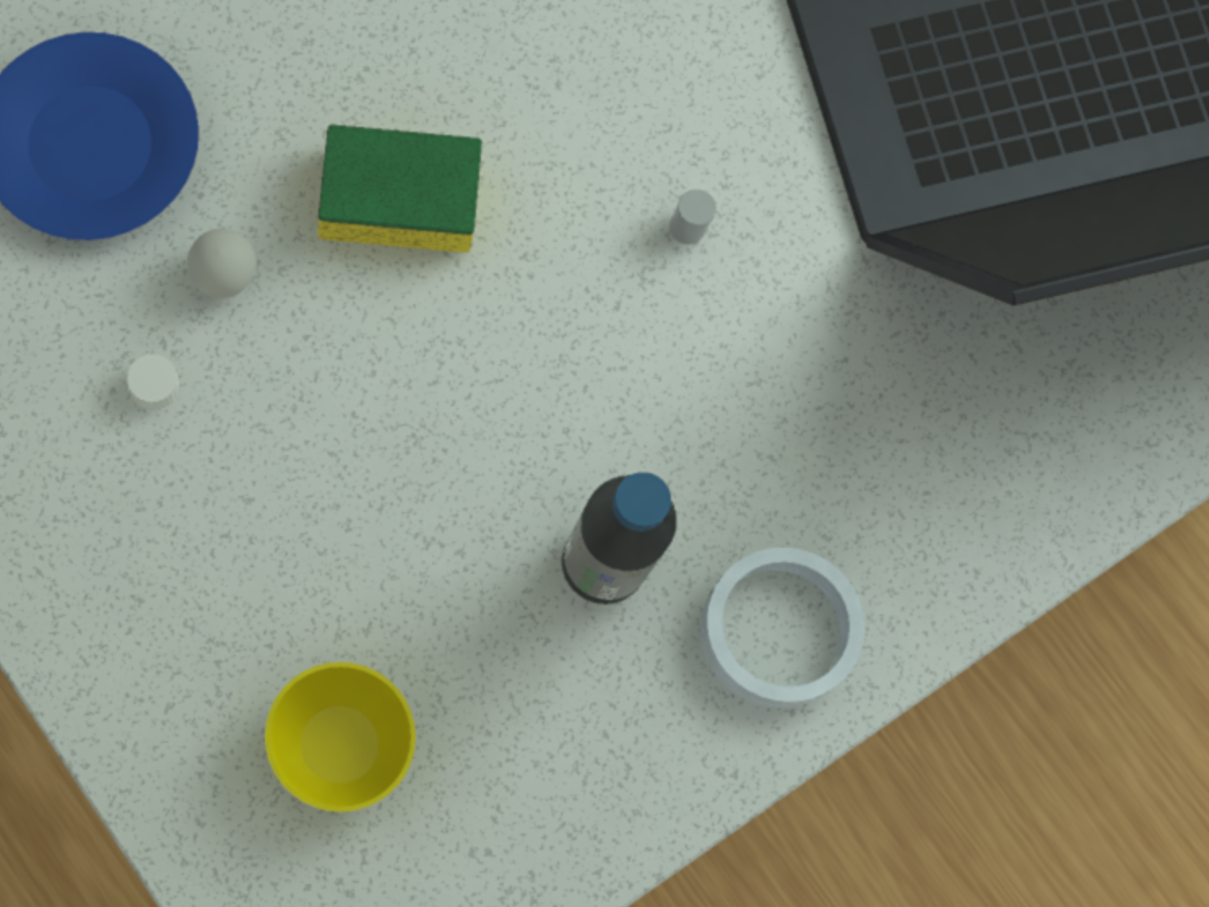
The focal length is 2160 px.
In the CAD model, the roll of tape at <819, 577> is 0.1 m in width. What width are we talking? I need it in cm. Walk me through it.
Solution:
Physical size = 10.0 cm (given)
Answer: 10.0 cm
